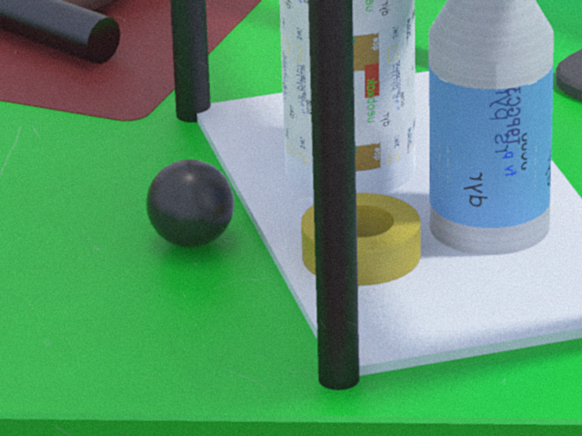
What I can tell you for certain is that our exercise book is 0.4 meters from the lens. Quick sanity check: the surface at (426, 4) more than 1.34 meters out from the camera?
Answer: yep
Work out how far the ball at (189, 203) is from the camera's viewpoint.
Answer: 1.37 meters
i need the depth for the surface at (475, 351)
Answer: 1.3 meters
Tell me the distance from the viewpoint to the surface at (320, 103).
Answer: 1.21 meters
